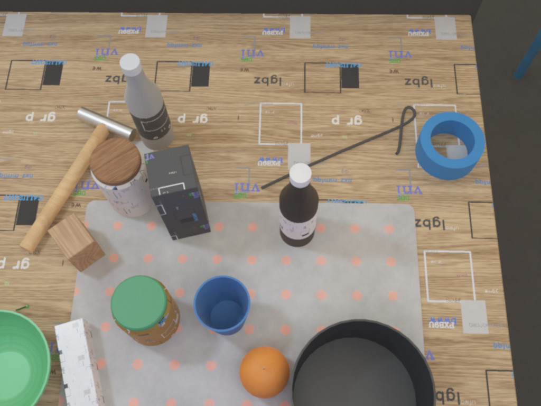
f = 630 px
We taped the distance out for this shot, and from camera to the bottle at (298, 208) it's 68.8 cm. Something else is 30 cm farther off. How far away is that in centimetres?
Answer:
98.8 cm
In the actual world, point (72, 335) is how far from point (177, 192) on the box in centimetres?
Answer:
21.6 cm
